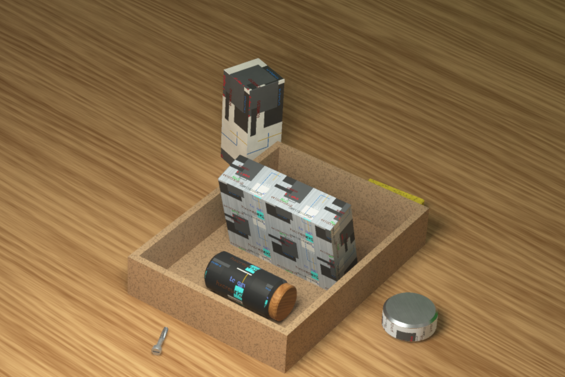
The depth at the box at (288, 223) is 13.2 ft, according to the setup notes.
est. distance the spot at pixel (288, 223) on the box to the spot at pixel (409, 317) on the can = 1.1 ft
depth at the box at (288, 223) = 13.2 ft
